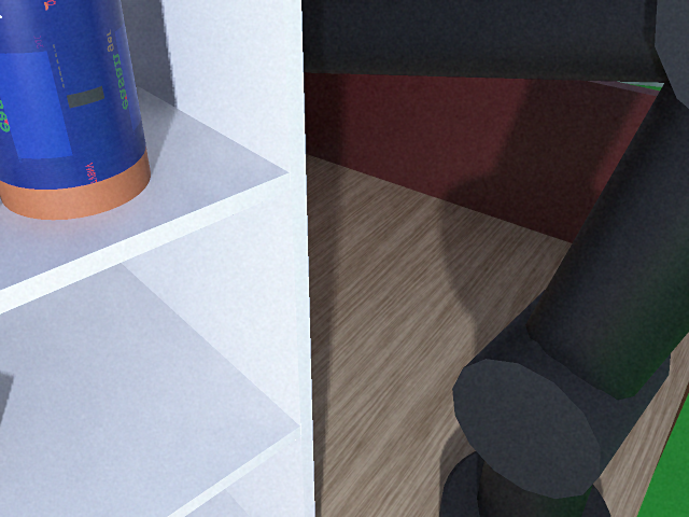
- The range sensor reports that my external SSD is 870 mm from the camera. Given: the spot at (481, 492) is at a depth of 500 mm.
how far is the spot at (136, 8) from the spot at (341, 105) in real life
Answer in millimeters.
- 640 mm
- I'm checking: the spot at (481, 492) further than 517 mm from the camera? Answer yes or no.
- No
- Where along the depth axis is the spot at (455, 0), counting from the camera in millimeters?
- 334 mm
